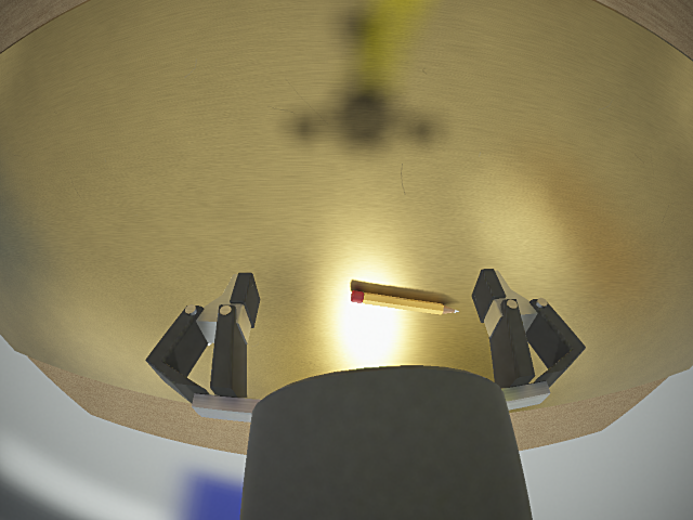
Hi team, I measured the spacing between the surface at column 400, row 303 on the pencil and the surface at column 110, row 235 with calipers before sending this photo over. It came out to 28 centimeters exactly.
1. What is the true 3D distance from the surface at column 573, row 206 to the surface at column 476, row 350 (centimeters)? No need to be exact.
20 centimeters
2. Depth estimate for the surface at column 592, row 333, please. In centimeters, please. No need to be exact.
33 centimeters
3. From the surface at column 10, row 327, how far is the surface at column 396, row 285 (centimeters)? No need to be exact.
79 centimeters
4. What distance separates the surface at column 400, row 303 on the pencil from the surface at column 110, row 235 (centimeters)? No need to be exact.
28 centimeters
